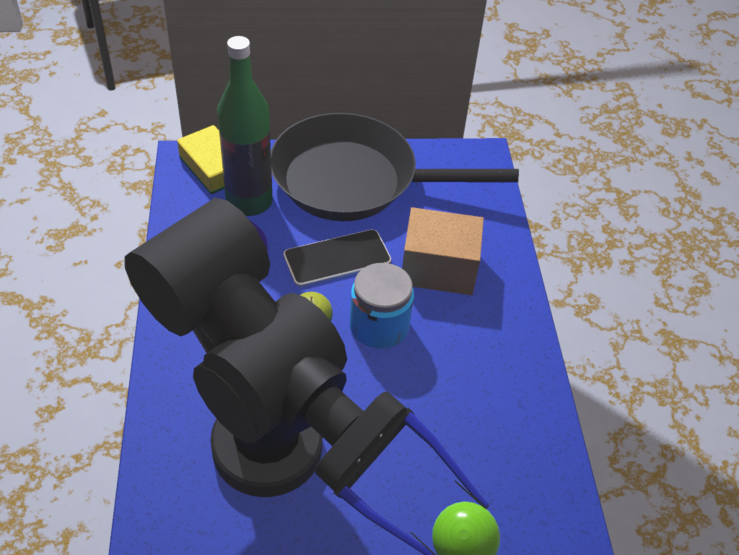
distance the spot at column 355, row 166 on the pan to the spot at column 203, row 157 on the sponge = 253 mm.
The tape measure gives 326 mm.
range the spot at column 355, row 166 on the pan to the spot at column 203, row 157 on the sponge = 326 mm.
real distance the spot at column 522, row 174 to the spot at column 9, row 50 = 2376 mm.
